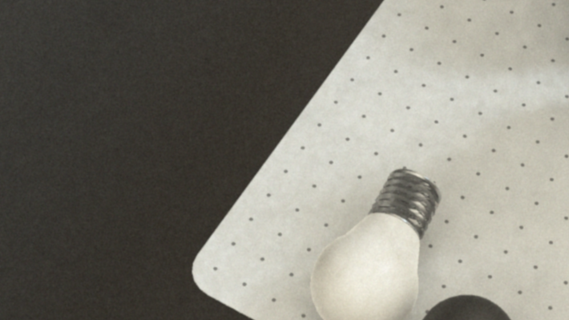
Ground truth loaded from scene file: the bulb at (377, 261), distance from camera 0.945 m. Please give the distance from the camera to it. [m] 0.945 m
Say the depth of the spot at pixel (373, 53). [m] roughly 1.073 m
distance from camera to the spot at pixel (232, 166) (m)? roughly 1.431 m
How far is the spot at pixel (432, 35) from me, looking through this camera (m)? roughly 1.08 m
